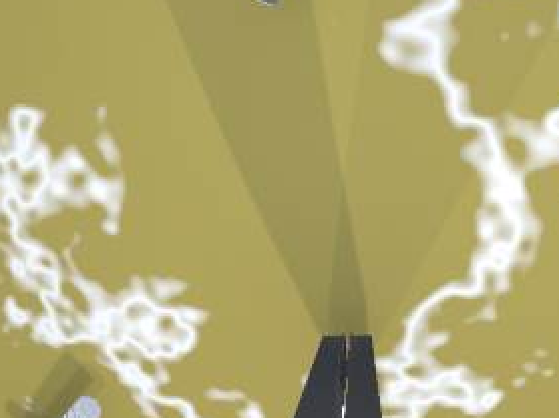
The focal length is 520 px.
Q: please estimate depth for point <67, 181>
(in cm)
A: 11.5 cm.
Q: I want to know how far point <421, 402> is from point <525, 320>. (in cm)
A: 3.5 cm.
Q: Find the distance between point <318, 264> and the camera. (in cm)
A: 11.2 cm.
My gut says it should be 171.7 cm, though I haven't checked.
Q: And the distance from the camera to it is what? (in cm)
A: 11.2 cm.
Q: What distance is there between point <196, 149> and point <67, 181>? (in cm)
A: 3.4 cm.
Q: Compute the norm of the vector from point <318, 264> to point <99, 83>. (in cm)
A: 6.1 cm.
